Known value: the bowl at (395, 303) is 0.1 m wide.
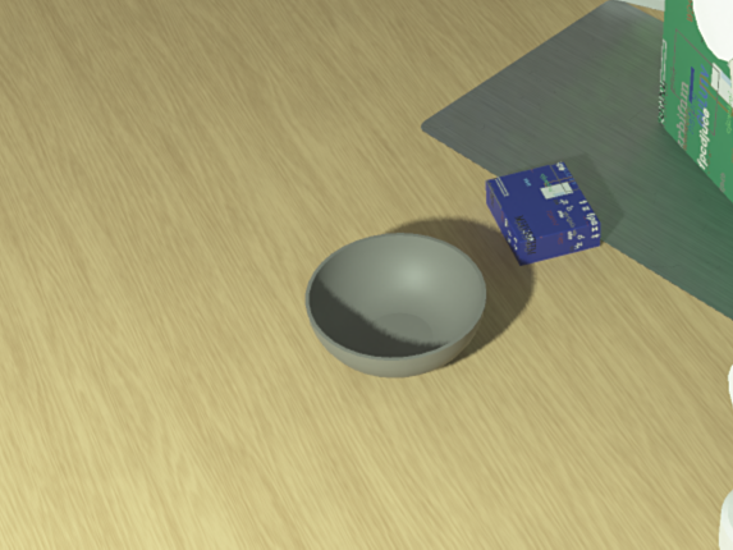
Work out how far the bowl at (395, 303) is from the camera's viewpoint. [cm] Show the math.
Actual size ≈ 10.0 cm (from the question)
Edges: (306, 305), (484, 305)
Size in pixels = 484 - 306 = 178 px
Focal length ≈ 1860 px
Depth = focal length × actual size / size in pixels = 1860 × 10.0 / 178 = 104.5 cm
